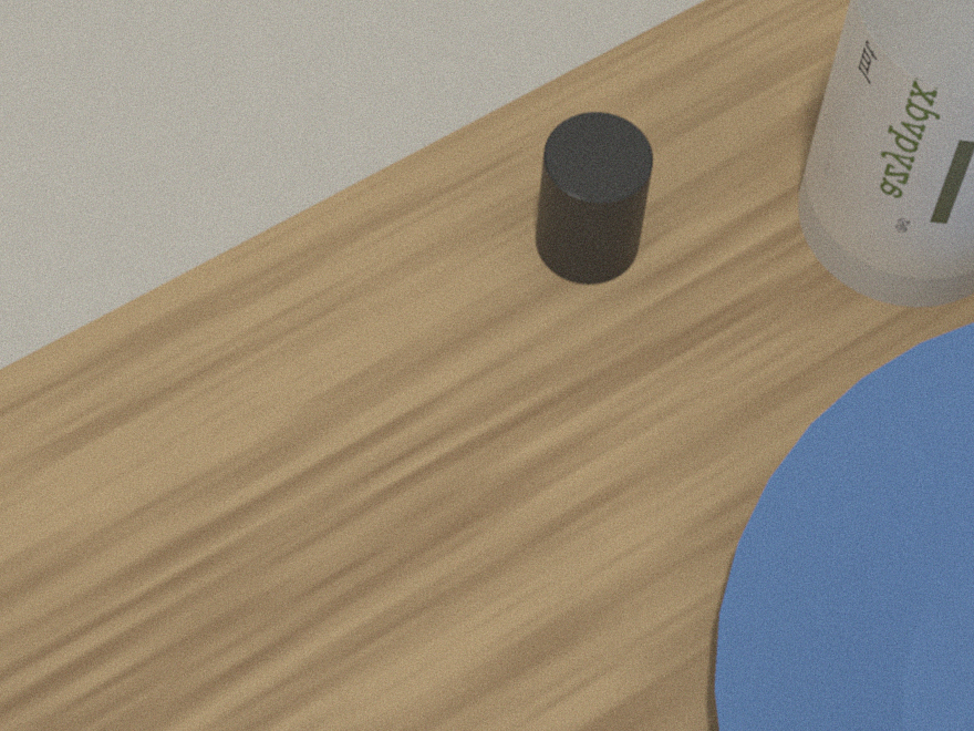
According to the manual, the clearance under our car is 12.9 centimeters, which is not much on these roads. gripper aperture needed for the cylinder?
My estimate is 2.8 centimeters.
